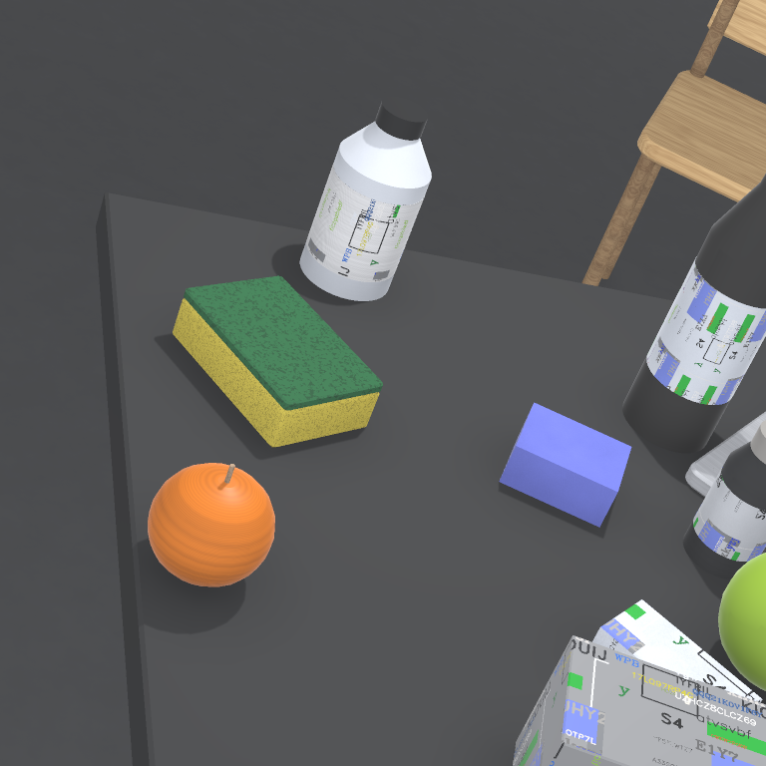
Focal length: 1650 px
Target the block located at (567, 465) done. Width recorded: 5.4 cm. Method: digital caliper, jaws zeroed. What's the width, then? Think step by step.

Physical size = 5.4 cm, as given
No estimate is needed, so the answer is 5.4 cm.
